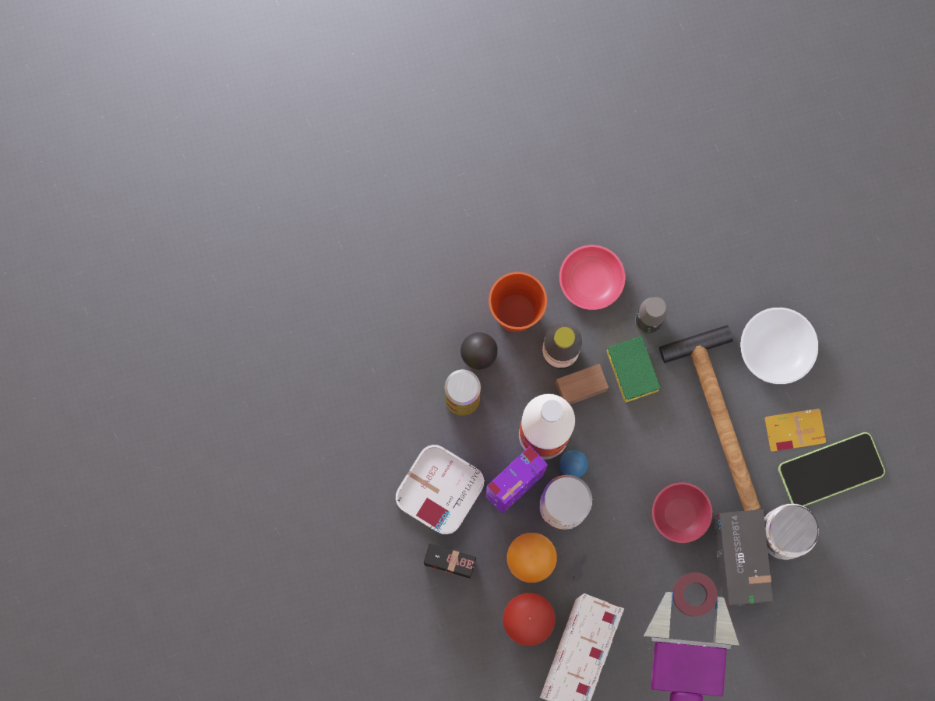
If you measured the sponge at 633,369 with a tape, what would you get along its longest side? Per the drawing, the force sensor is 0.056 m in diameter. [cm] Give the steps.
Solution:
Distance from the camera: about 327.1 cm
Endpoints: (623, 342), (642, 396)
Apparent size = sqrt((642 - 623)^2 + (396 - 342)^2) = 57 px
Focal length: about 2150 px
Real size = distance from the camera * apparent size / focal length = 327.1 * 57 / 2150 = 8.7 cm
